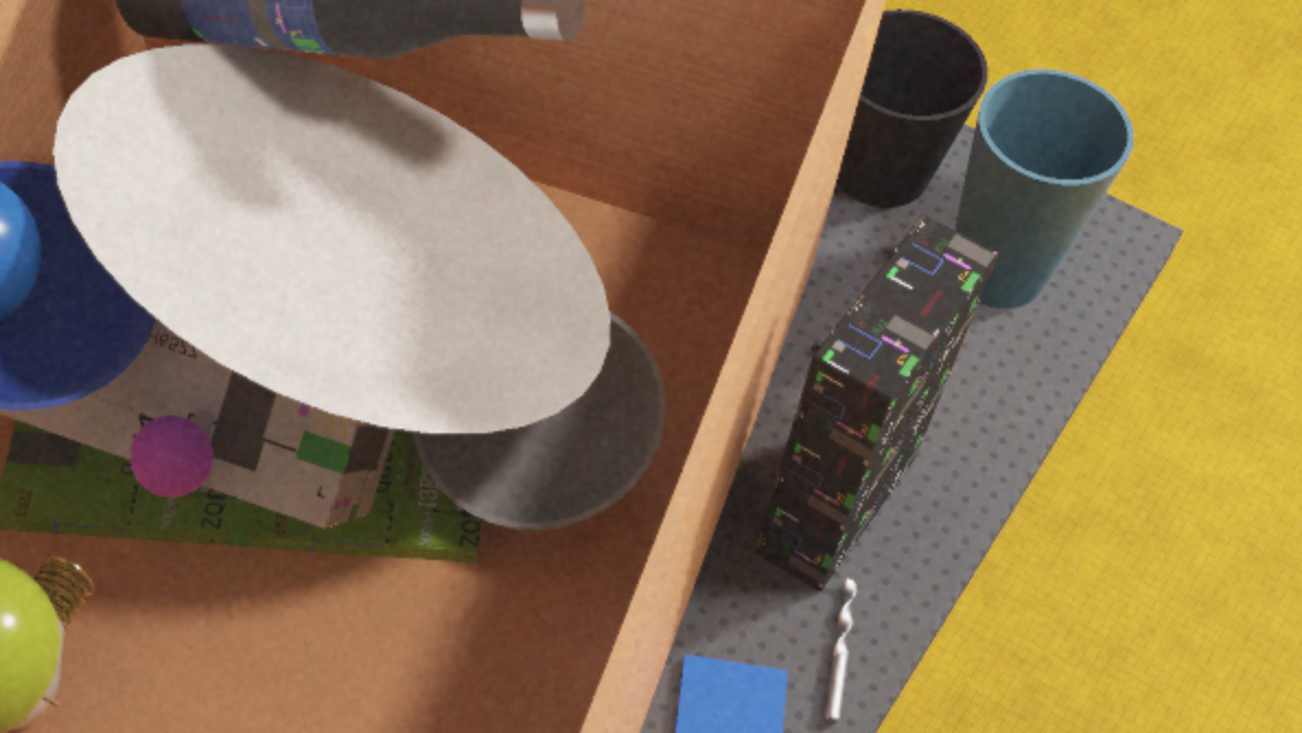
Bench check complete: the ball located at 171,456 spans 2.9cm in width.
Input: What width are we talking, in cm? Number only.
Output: 2.9
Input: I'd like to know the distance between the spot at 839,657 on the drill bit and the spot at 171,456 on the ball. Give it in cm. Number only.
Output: 27.2
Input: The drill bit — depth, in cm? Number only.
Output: 72.7
